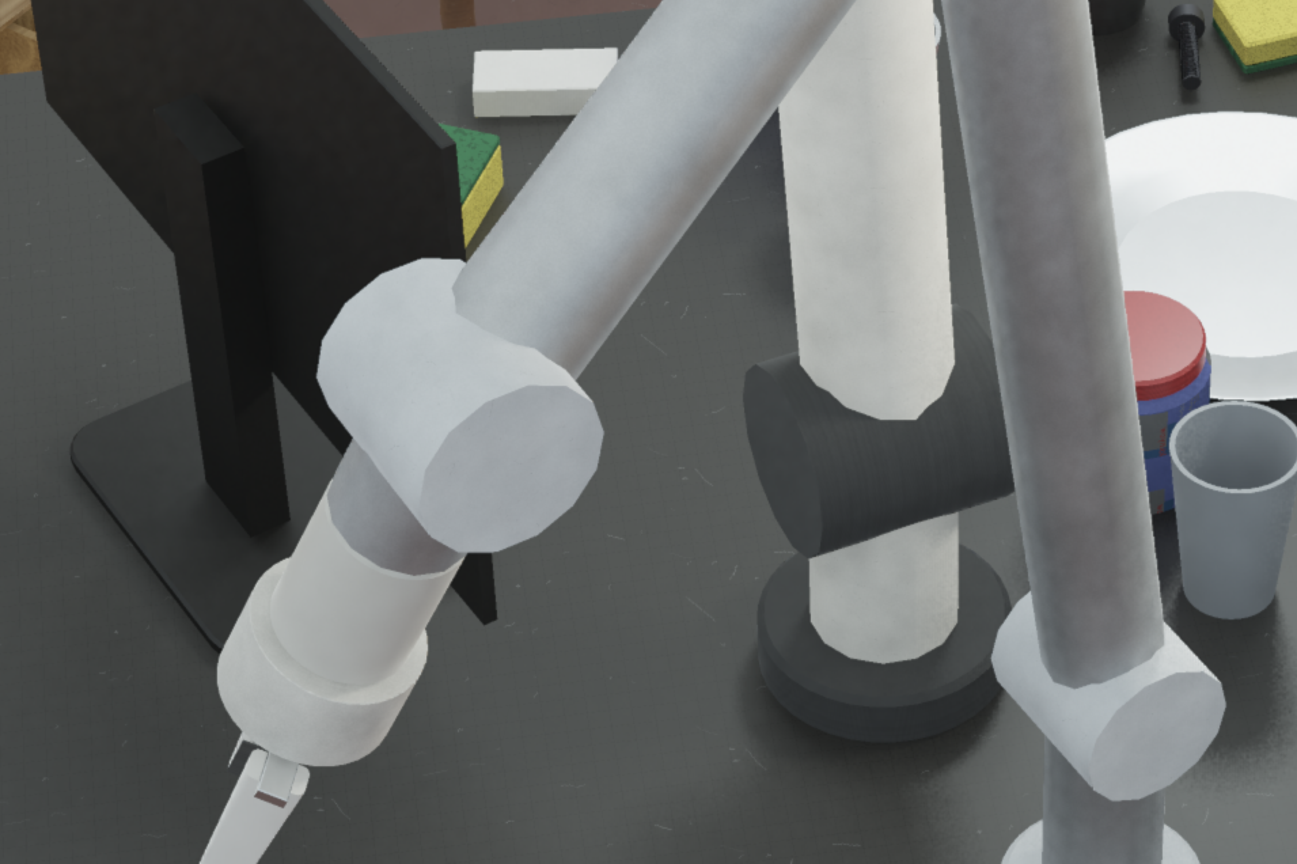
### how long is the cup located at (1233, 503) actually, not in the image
0.4 feet.

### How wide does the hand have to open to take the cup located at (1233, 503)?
0.2 feet.

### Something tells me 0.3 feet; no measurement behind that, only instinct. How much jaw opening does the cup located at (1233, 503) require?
0.2 feet.

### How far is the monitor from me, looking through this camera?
8.2 feet.

